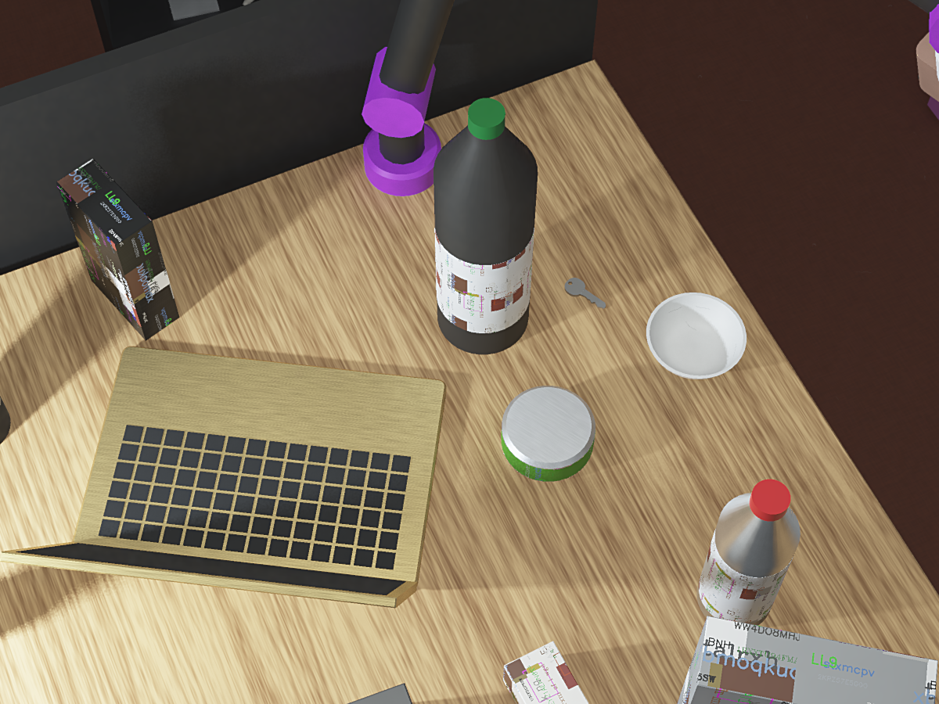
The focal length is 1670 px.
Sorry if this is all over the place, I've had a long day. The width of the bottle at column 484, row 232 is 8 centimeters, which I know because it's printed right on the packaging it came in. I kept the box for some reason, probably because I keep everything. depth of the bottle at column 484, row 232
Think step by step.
True size ~ 8.0 cm, as given
Opposite edges: (435, 226), (534, 226)
Size in pixels = 534 - 435 = 99 px
Distance = focal length * true size / size in pixels = 1670 * 8.0 / 99 = 134.9 cm
